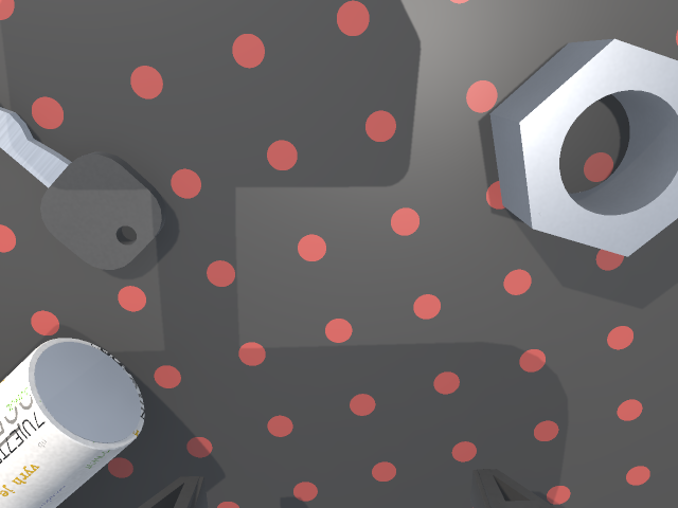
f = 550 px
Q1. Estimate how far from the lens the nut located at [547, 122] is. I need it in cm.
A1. approximately 8.9 cm

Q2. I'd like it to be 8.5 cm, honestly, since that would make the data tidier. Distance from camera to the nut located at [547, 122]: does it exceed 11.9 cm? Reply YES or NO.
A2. NO

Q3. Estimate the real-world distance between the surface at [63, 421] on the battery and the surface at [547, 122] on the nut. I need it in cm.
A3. approximately 9.8 cm

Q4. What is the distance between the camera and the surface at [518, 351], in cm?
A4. approximately 12.2 cm

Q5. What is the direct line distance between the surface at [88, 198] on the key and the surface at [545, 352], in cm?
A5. approximately 10.1 cm

